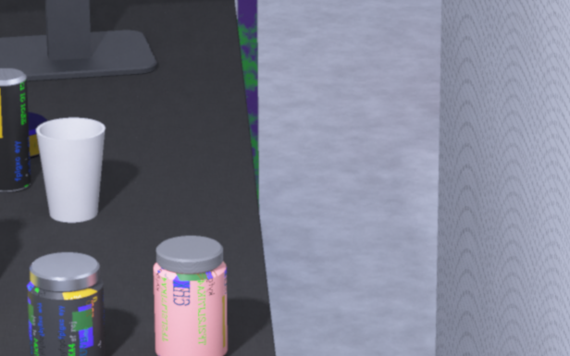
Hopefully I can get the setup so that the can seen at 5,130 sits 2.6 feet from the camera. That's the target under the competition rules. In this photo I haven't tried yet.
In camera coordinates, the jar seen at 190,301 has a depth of 7.5 feet.
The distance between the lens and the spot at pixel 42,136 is 8.6 feet.
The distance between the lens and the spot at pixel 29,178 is 9 feet.
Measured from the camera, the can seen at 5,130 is 8.9 feet away.
